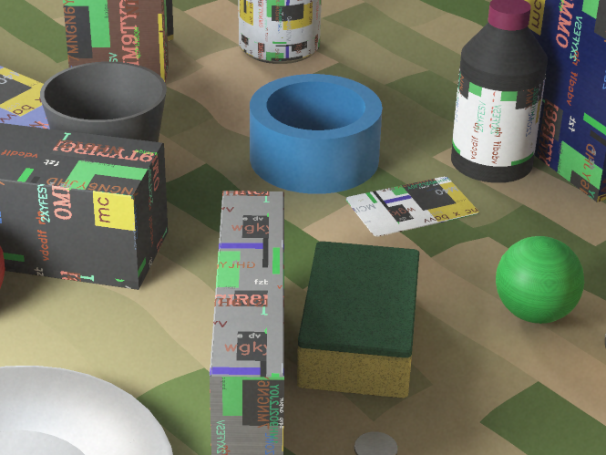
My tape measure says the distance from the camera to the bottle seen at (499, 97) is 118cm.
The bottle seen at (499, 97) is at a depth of 118cm.
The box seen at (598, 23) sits 114cm from the camera.
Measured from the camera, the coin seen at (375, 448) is 93cm away.
